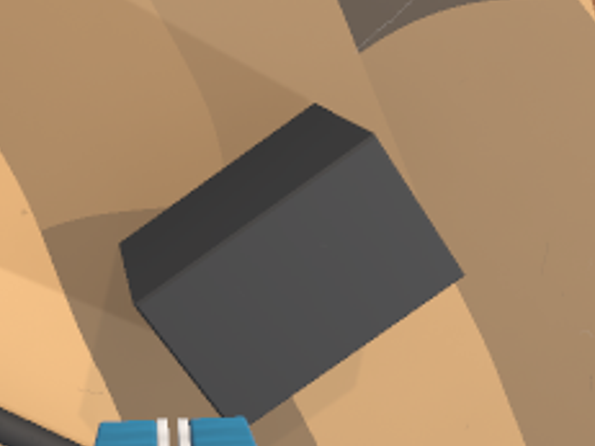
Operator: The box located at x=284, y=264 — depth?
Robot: 19.9 cm
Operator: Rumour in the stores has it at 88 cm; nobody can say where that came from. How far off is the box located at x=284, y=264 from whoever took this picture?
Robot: 19.9 cm
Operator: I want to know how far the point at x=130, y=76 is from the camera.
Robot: 22.6 cm
